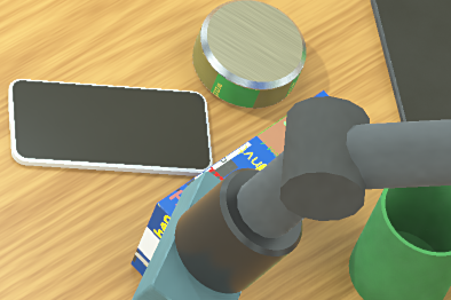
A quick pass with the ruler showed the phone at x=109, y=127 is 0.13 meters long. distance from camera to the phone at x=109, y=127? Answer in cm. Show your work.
True span = 13.0 cm (as stated)
Edge pixels: (10, 121), (208, 134)
Span in pixels = sqrt((208 - 10)**2 + (134 - 121)**2) = 198 px
Focal length ~ 3890 px
Distance = focal length * true span / span in pixels = 3890 * 13.0 / 198 = 255.4 cm
